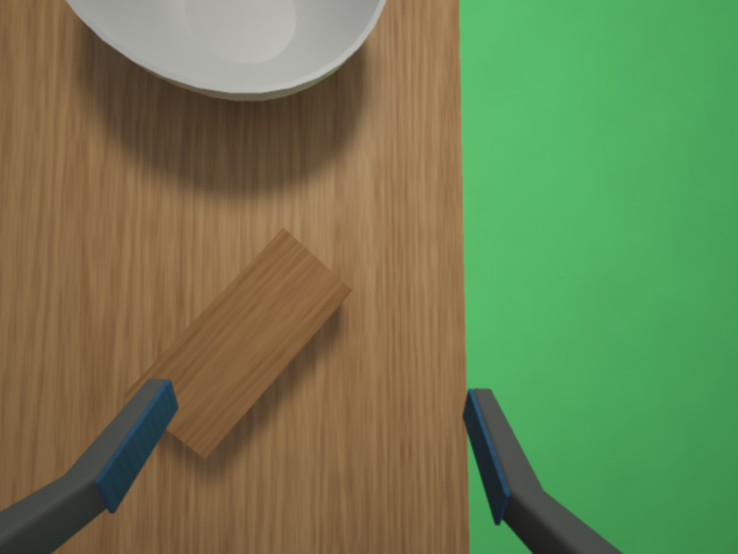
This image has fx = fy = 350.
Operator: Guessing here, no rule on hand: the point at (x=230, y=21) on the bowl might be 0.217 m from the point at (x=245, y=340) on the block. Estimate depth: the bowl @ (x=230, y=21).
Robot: The camera is 0.225 m from the bowl @ (x=230, y=21).
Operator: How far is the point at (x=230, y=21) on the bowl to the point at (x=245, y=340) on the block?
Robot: The distance is about 0.204 m.
